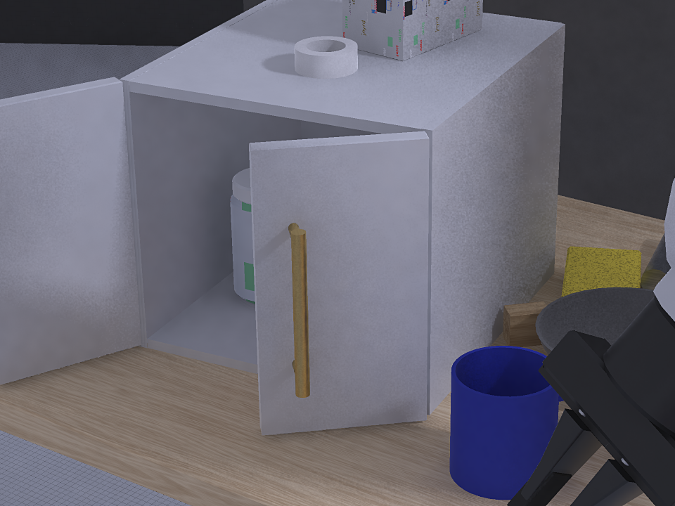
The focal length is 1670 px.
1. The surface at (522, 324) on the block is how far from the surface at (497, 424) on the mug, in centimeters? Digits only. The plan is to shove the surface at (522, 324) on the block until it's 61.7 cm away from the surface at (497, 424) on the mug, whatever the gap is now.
23.9
